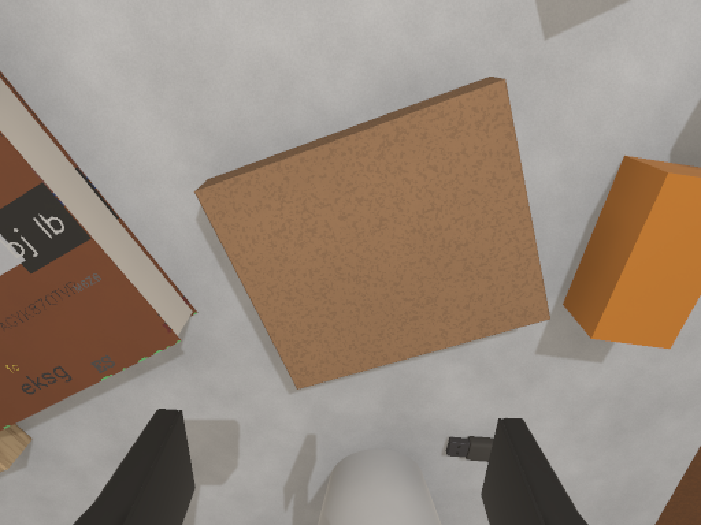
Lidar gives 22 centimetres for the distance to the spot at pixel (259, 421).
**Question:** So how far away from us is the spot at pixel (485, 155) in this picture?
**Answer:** 14.6 centimetres.

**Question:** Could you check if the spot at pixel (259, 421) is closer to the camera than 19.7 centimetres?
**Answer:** No.

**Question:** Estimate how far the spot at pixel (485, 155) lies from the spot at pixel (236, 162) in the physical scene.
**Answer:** 8.8 centimetres.

